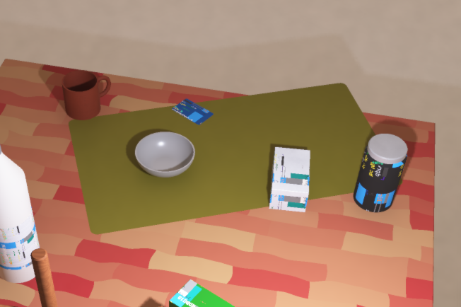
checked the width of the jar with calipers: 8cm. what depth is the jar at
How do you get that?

Actual size = 8.0 cm (your figure)
Edges: (360, 166), (400, 179)
Size in the image = √((400 - 360)² + (179 - 166)²) = 42 px
Focal length ≈ 760 px
Distance = focal length · actual size / size in the image = 760 · 8.0 / 42 = 144.8 cm
